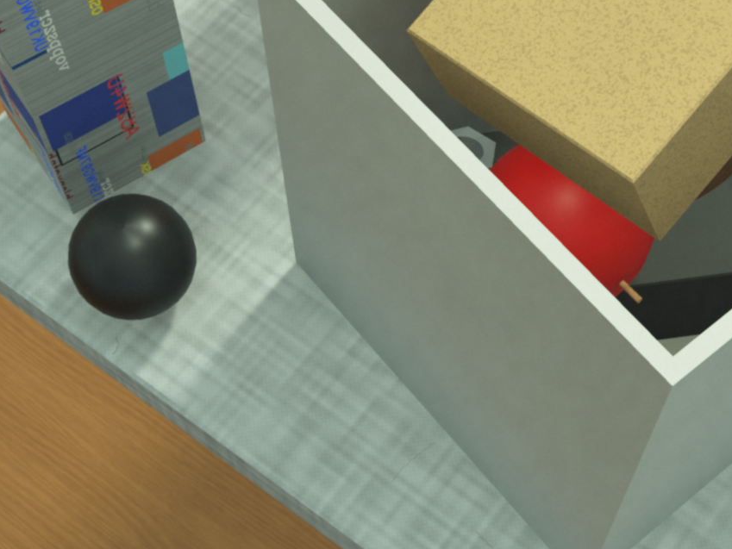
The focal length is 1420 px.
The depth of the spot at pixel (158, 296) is 621 millimeters.
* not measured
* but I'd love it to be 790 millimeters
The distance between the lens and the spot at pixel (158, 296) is 621 millimeters.
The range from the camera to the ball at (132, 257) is 610 millimeters.
